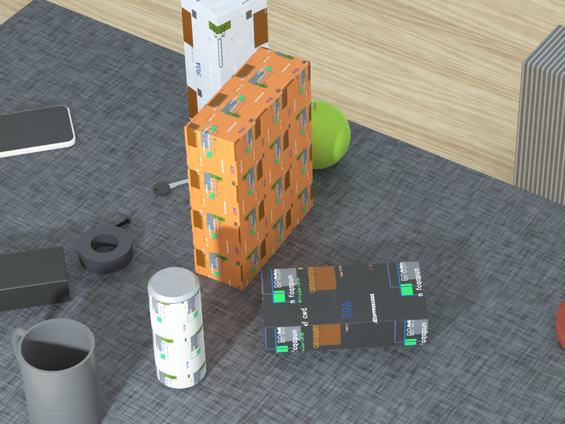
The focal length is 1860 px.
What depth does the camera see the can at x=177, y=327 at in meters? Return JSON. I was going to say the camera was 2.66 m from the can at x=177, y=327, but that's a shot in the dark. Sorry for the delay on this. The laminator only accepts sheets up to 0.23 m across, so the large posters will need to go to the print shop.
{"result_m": 1.9}

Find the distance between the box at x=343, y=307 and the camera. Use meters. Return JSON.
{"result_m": 2}

